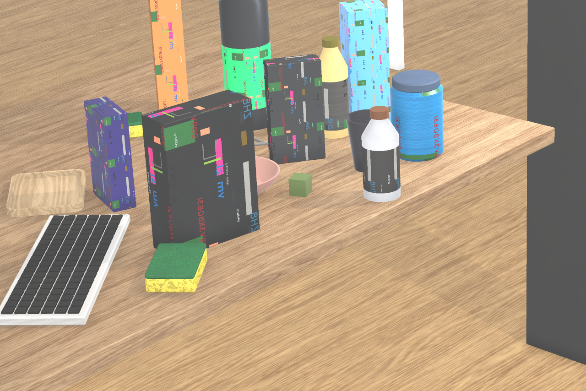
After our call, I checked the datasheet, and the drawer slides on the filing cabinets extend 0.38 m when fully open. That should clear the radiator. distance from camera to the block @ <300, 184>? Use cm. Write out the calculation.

Actual size ~ 3.7 cm
Edge pixels: (289, 184), (311, 184)
Size in pixels = 311 - 289 = 22 px
Focal length ~ 1640 px
Distance = focal length * actual size / size in pixels = 1640 * 3.7 / 22 = 275.8 cm
